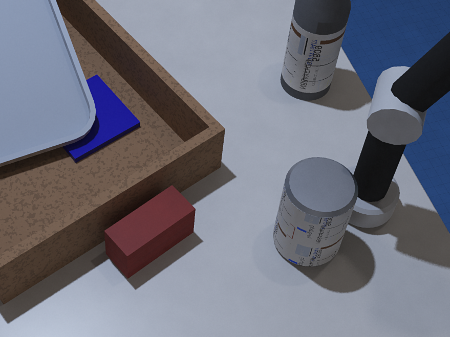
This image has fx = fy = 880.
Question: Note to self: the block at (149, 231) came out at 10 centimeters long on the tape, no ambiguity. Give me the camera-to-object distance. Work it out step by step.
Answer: Physical span ≈ 10.0 cm (your figure)
Edges: (110, 258), (189, 203)
Apparent span = sqrt((189 - 110)^2 + (258 - 203)^2) = 96 px
Distance from the camera = focal length * physical span / apparent span = 880 * 10.0 / 96 = 91.7 cm
